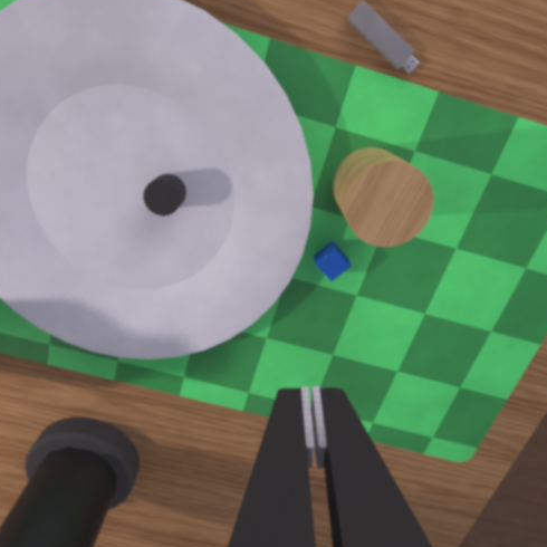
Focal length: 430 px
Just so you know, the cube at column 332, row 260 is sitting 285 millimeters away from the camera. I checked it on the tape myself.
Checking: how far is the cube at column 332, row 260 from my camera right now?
285 millimeters

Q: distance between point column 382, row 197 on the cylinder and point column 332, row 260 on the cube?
68 millimeters

